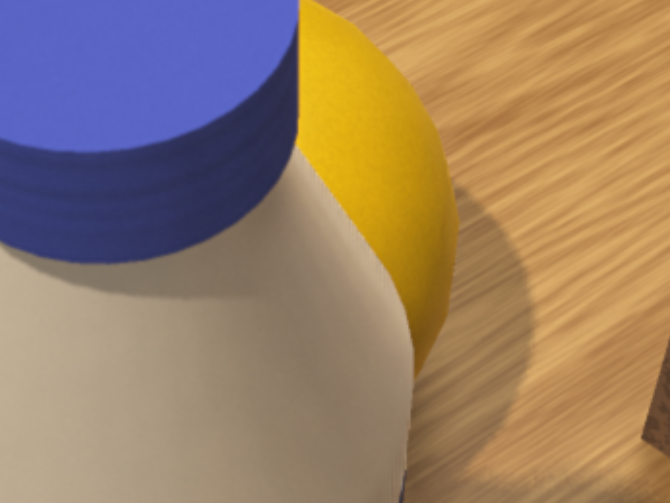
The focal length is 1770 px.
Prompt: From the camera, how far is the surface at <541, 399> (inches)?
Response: 11.7

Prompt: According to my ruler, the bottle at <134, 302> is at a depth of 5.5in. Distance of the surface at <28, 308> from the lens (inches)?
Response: 5.6

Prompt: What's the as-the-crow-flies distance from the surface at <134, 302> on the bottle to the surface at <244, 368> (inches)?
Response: 0.5

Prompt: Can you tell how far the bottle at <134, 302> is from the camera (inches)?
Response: 5.5

